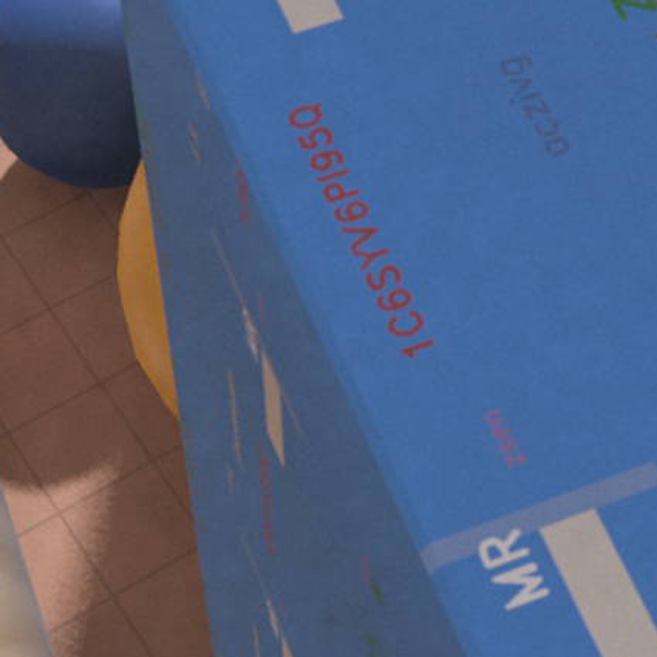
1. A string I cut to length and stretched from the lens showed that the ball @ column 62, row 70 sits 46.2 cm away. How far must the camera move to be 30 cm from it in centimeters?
16.2 cm
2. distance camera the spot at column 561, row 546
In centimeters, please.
19.1 cm
